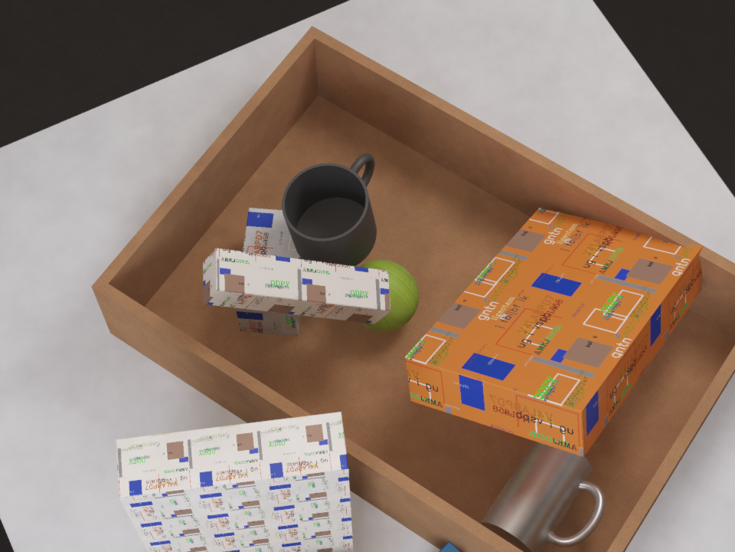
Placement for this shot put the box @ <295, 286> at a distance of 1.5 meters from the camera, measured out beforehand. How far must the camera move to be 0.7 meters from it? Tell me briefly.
That would be 0.8 meters.
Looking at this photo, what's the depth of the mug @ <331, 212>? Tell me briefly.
1.63 meters.
